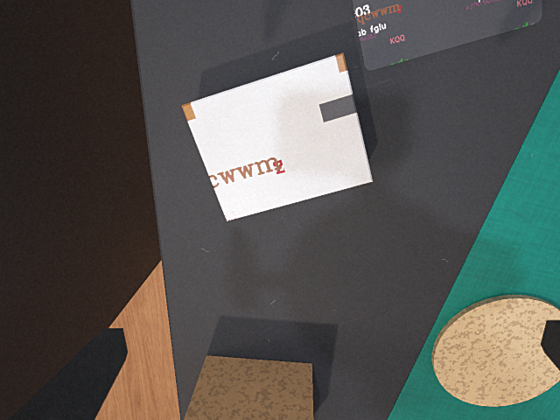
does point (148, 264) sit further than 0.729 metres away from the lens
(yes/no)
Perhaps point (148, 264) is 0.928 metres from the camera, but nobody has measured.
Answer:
yes
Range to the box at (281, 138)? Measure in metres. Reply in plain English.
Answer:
About 0.168 metres.
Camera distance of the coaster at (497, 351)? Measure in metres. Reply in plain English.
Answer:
The camera is 0.231 metres from the coaster at (497, 351).
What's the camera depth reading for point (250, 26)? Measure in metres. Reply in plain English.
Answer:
Maybe 0.176 metres.
